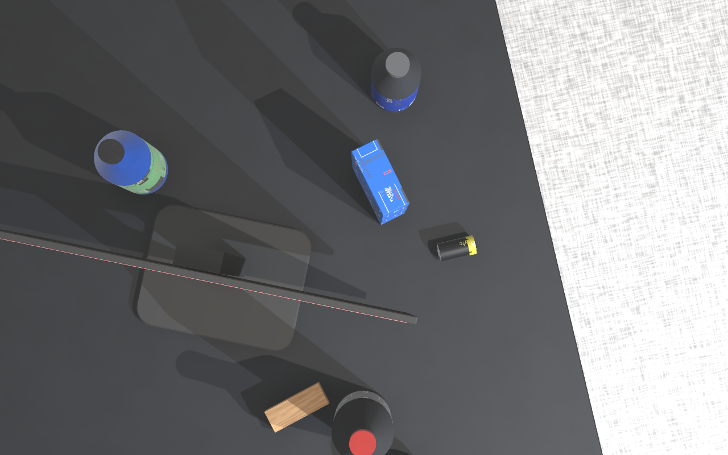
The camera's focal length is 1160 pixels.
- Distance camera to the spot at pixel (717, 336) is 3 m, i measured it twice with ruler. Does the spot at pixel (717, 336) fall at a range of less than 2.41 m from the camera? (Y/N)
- N
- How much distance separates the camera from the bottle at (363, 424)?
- 1.81 m
